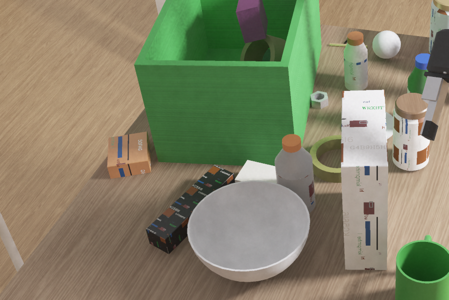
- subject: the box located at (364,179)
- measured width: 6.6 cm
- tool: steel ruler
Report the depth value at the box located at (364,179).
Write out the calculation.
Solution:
Physical size ≈ 6.6 cm (as stated)
Opposite edges: (341, 180), (387, 180)
Size in the image = 387 - 341 = 46 px
Focal length ≈ 770 px
Depth = focal length · physical size / size in the image = 770 · 6.6 / 46 = 110.5 cm
